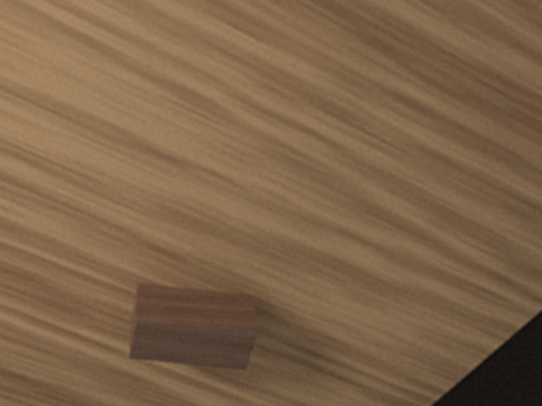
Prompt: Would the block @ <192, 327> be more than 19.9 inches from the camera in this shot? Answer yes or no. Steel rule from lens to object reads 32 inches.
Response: yes

